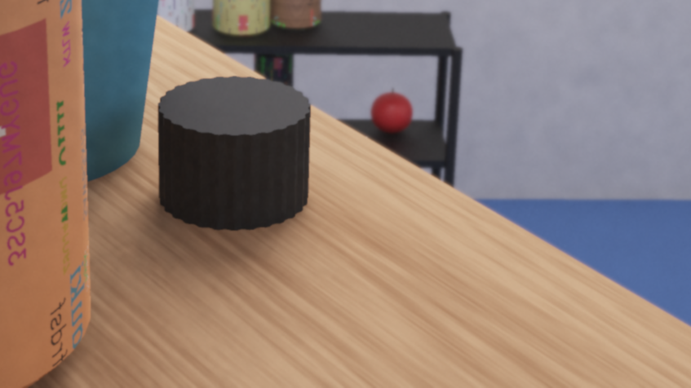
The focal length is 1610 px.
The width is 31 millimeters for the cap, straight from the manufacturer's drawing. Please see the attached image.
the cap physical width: 31 millimeters
